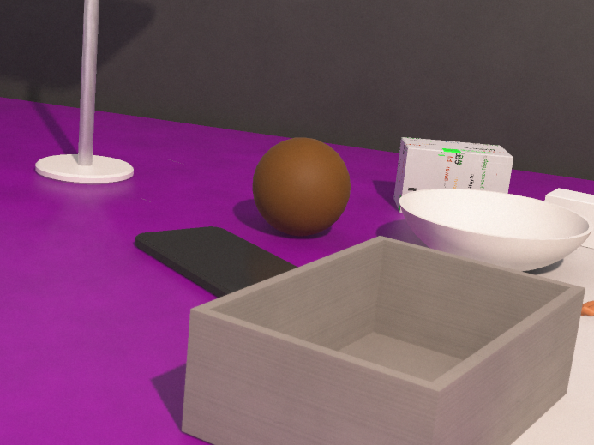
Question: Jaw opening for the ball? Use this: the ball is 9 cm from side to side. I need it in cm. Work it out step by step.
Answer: True size: about 9.0 cm (your figure)
There's nothing to calculate: the width is 9.0 cm.
